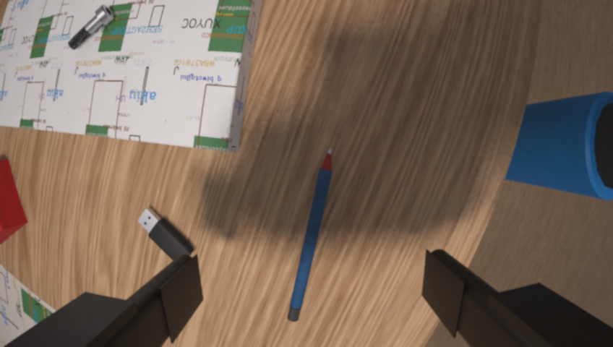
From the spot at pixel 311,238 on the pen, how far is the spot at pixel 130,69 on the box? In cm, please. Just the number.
14.5
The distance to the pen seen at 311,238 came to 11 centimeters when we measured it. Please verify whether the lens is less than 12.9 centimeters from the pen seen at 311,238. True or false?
true
